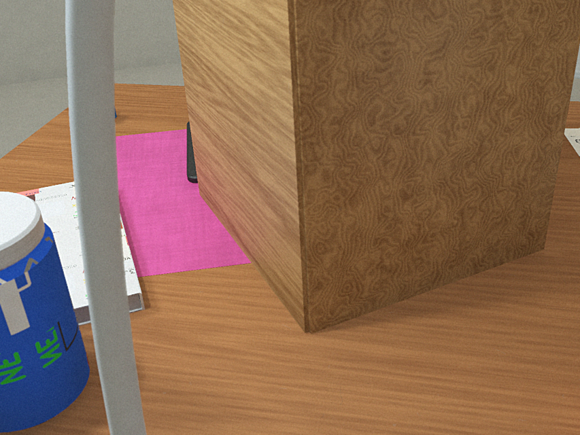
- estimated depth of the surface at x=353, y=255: 0.47 metres
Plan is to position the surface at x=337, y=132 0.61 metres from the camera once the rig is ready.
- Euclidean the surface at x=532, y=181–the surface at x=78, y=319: 0.36 metres
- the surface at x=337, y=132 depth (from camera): 0.42 metres
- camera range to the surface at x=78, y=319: 0.51 metres
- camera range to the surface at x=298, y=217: 0.44 metres
